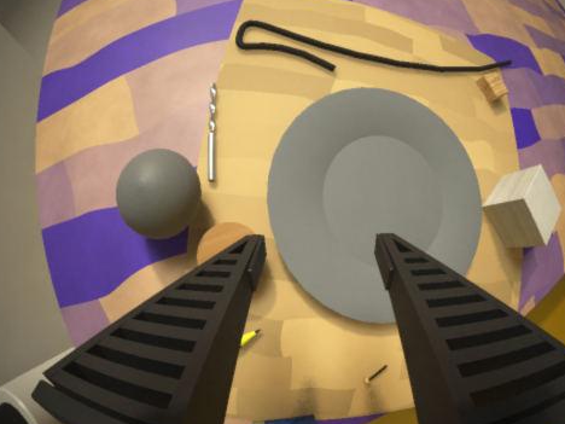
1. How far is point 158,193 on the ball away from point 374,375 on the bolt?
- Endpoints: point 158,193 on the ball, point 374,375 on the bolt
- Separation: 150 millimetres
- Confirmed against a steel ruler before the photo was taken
150 millimetres
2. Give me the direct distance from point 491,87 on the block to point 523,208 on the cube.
113 millimetres
